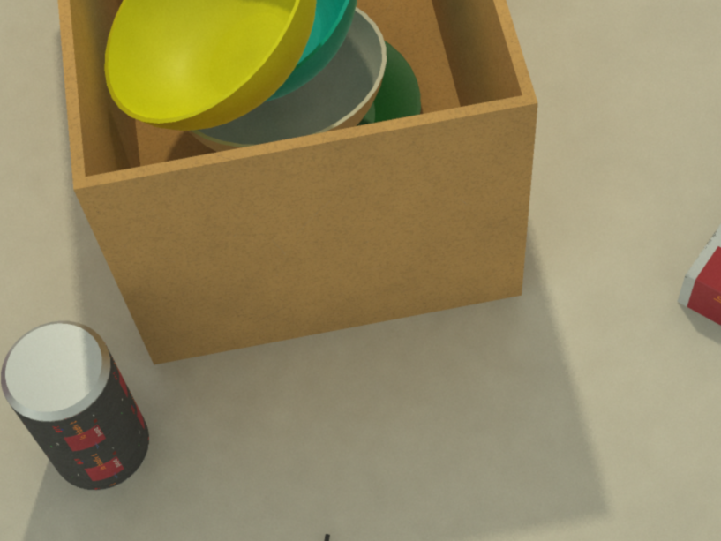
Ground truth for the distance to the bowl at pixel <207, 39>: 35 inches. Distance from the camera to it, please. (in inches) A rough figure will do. 35 inches
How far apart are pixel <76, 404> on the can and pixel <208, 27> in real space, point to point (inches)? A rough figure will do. Roughly 11 inches
